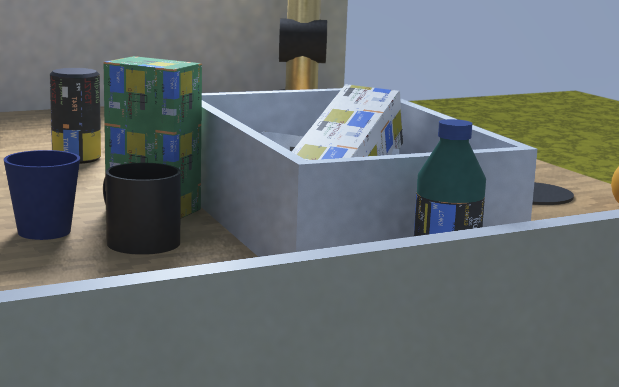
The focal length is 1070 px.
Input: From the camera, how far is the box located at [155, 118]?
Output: ~118.2 centimeters
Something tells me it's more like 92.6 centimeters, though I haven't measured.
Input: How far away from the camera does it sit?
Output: ~118.2 centimeters
